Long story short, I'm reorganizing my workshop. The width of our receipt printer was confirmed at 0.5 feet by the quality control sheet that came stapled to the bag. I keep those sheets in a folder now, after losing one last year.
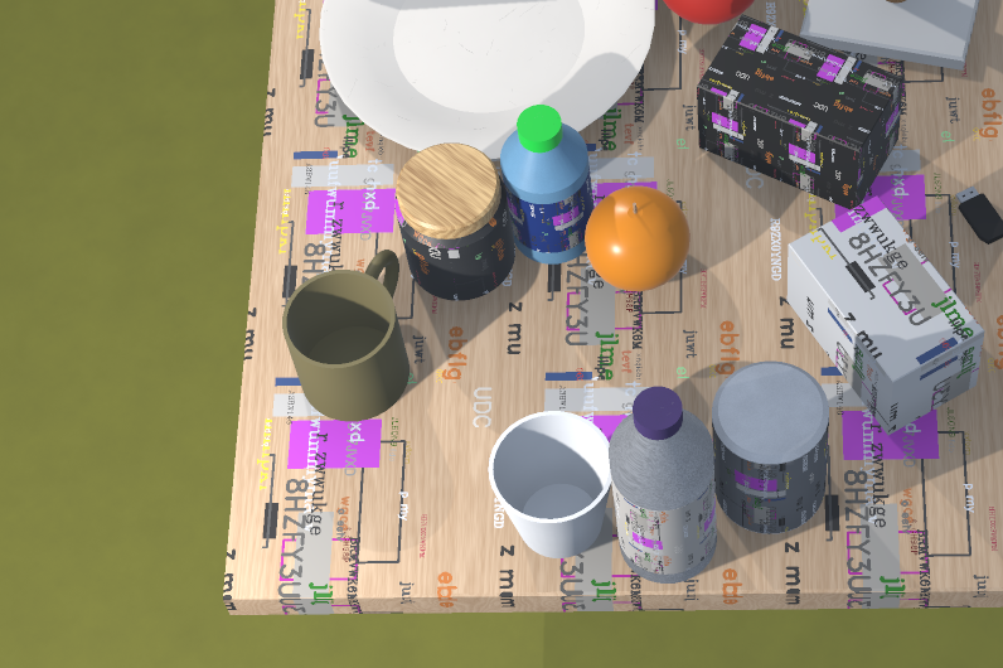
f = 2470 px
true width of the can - 0.2 feet
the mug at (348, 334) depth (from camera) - 5.7 feet
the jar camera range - 5.5 feet
